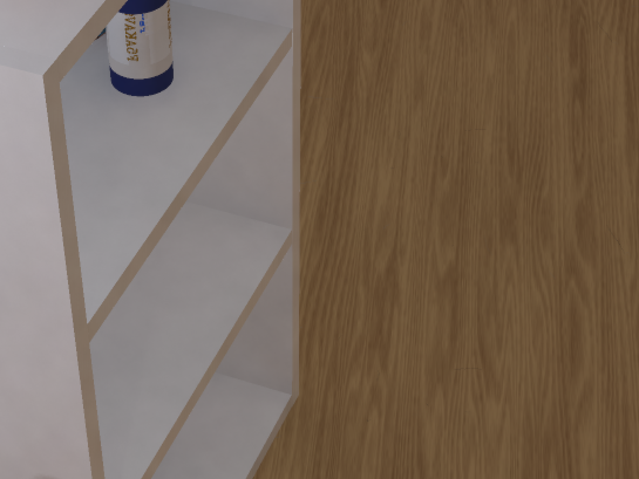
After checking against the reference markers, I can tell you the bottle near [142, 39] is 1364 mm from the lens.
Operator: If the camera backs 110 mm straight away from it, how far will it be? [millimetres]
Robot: 1474 mm
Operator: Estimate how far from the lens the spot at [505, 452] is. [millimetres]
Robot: 1750 mm
